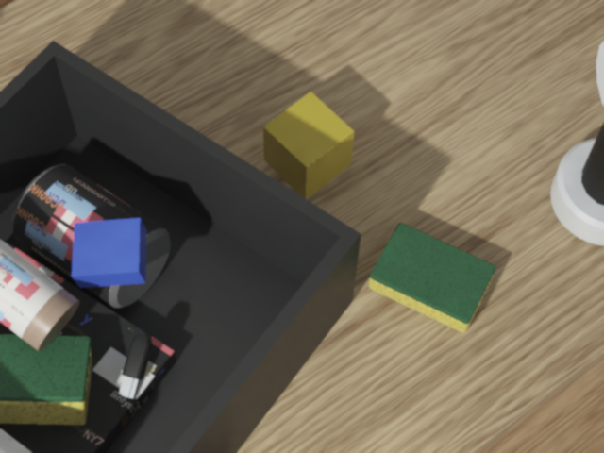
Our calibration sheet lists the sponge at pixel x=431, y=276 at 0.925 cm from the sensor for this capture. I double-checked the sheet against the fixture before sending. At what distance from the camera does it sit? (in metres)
Roughly 0.925 m. The 0.925 cm figure must have the wrong number or unit.
